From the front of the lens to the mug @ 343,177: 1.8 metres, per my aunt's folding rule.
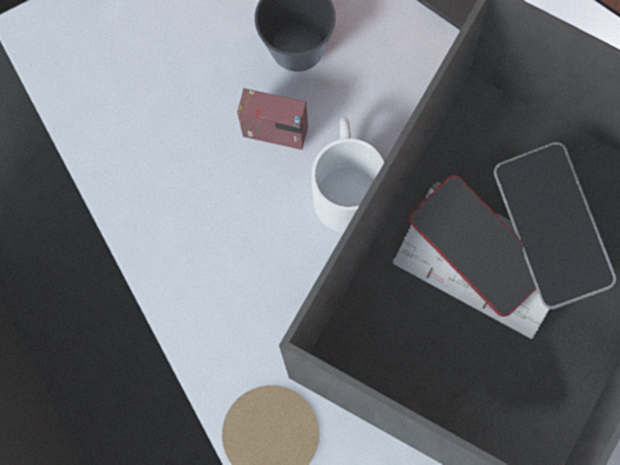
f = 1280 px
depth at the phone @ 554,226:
1.7 metres
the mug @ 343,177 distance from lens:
1.8 metres
